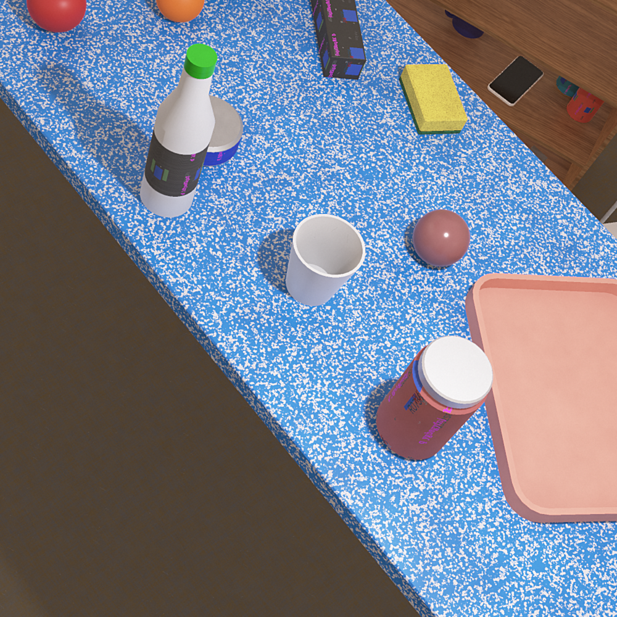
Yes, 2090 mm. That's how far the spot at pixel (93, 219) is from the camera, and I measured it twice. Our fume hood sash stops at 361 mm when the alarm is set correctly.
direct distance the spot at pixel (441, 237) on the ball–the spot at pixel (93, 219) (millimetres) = 1131
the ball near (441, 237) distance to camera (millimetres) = 1107
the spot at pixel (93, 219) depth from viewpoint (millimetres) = 2090
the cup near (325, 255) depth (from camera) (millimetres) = 1097
